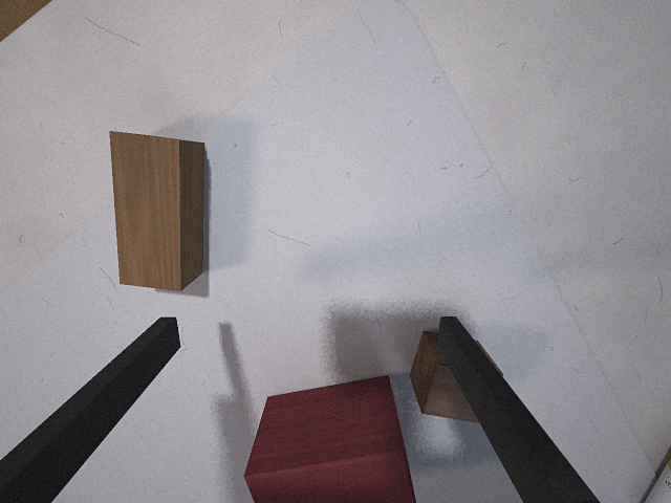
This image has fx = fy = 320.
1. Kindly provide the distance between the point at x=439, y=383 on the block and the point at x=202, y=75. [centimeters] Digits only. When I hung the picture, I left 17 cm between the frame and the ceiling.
17
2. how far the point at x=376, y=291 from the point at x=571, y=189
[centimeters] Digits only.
10
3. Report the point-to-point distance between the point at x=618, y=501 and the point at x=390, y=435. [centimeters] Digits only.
18
